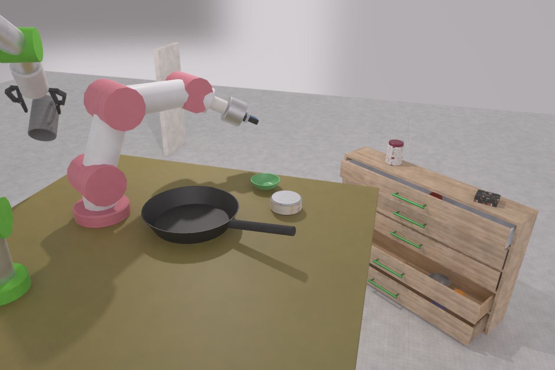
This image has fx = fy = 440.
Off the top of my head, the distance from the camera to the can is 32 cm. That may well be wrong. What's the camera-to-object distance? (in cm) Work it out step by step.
Real size ≈ 8.2 cm
Edge pixels: (270, 203), (301, 203)
Size in the image = 301 − 270 = 31 px
Distance from the camera = focal length × real size / size in the image = 440 × 8.2 / 31 = 116.4 cm
